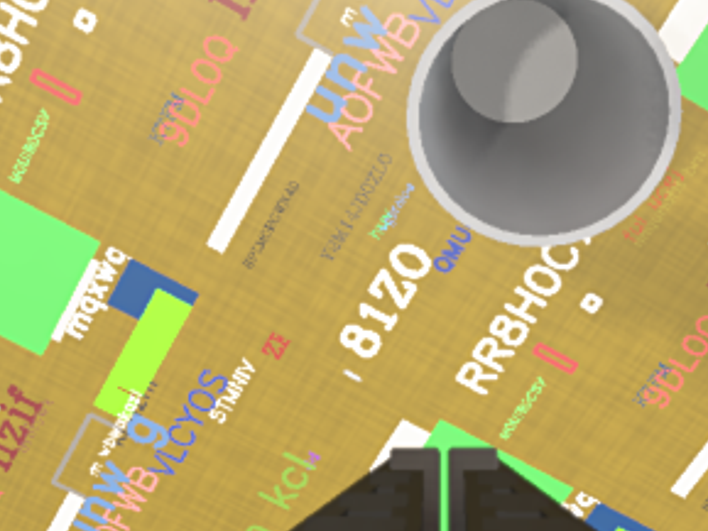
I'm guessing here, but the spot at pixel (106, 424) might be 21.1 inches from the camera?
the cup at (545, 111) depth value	12.5 inches
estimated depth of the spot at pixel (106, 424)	14.9 inches
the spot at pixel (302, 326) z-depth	14.1 inches
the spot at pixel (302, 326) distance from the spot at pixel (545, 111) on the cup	4.7 inches
